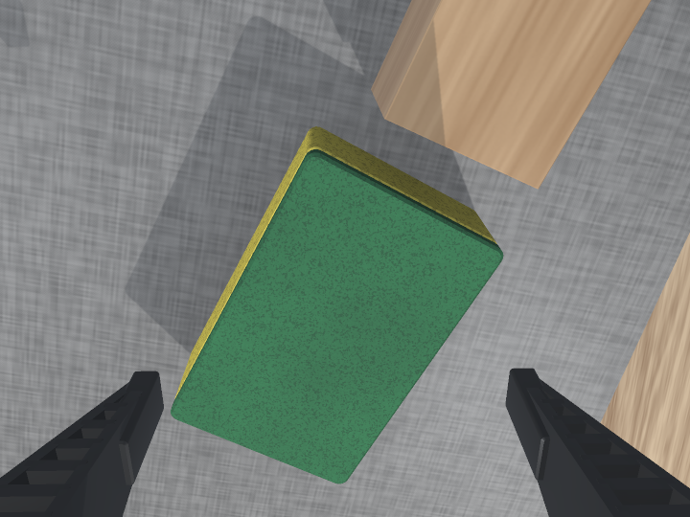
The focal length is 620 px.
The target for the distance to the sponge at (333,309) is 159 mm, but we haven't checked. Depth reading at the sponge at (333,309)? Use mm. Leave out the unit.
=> 204
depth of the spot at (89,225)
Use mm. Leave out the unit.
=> 232
